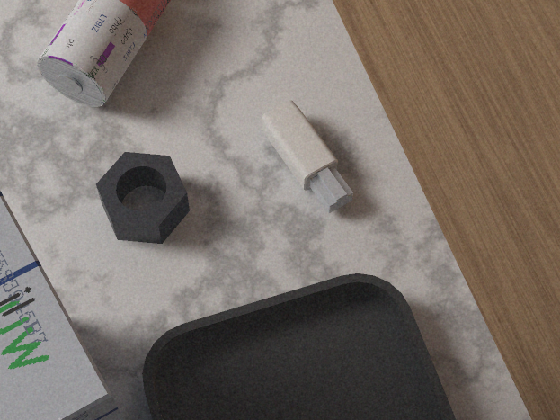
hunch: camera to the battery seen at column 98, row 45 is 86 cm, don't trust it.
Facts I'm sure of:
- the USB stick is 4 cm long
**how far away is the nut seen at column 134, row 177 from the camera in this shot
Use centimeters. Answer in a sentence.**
It's roughly 45 cm from the lens.

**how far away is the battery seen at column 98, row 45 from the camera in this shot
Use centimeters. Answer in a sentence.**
It's roughly 45.2 cm from the lens.

